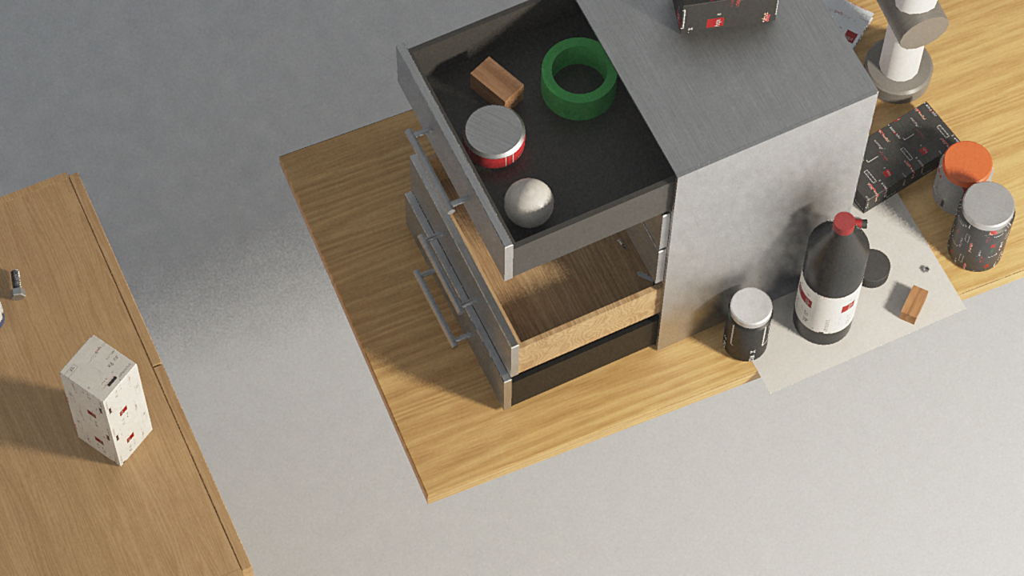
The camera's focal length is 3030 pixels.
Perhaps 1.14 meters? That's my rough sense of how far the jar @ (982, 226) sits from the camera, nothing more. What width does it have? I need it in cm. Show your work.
Depth ≈ 443.4 cm
Opposite edges: (955, 217), (1008, 235)
Span in pixels = √((1008 - 955)² + (235 - 217)²) = 56 px
Physical span = depth × span in pixels / focal length = 443.4 × 56 / 3030 = 8.2 cm
